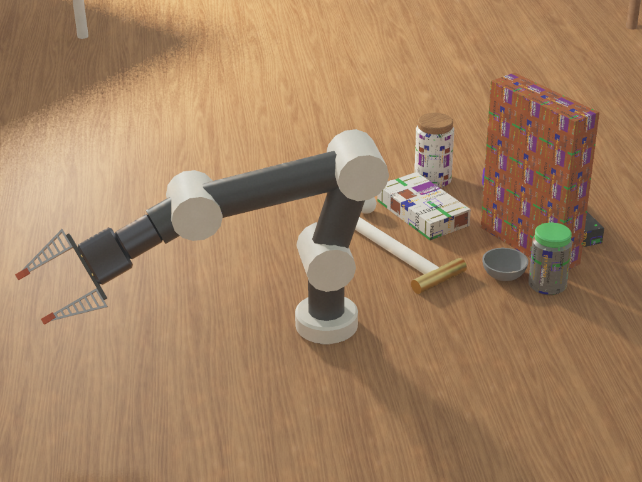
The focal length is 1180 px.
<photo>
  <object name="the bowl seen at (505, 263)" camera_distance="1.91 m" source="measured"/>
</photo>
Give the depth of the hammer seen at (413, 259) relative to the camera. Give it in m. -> ~1.9 m
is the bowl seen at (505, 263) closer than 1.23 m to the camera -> No
